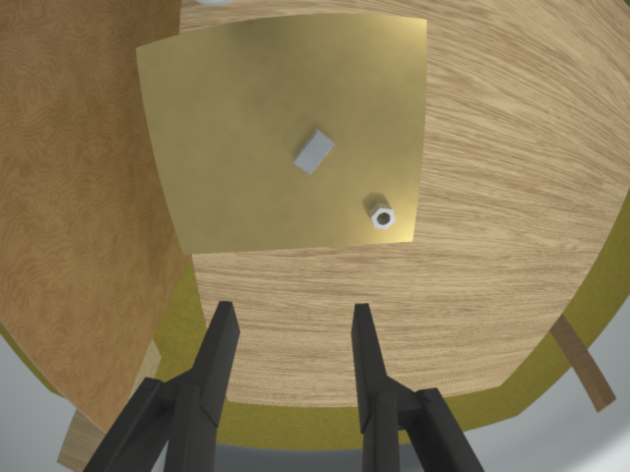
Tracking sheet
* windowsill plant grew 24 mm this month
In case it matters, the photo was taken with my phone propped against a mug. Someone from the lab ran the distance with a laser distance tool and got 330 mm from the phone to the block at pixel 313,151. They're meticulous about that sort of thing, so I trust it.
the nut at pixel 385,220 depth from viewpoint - 401 mm.
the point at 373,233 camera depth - 421 mm.
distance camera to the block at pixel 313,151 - 330 mm.
